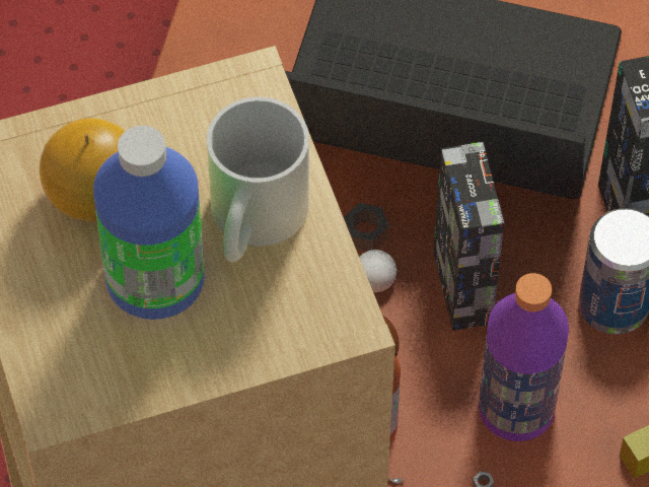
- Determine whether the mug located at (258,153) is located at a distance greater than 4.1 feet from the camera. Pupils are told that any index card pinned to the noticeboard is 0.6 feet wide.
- yes
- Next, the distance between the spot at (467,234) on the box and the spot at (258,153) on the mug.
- 1.6 feet
